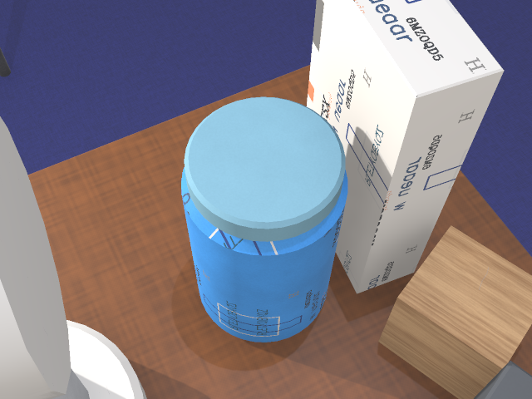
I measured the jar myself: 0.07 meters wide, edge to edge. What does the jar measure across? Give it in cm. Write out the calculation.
Real span = 7.0 cm (given)
So the width is 7.0 cm.
